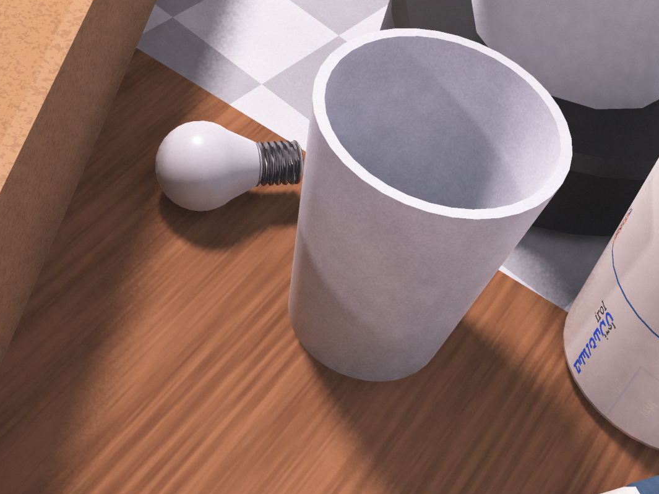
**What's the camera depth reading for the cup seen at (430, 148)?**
Approximately 360 millimeters.

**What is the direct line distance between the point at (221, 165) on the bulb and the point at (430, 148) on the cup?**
Roughly 61 millimeters.

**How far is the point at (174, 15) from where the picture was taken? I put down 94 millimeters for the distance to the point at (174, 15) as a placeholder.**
Somewhere near 447 millimeters.

